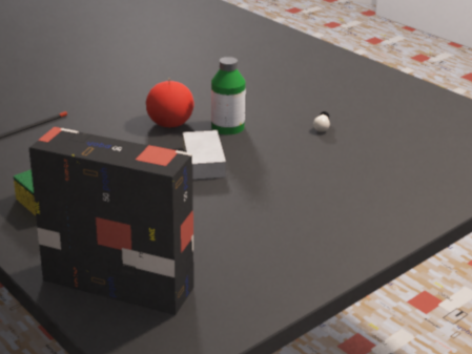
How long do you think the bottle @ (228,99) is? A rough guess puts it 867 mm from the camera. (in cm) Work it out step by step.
Depth ~ 143.3 cm
Opposite edges: (228, 57), (228, 133)
Apparent span = 133 - 57 = 76 px
Focal length ~ 850 px
Real span = depth * apparent span / focal length = 143.3 * 76 / 850 = 12.8 cm
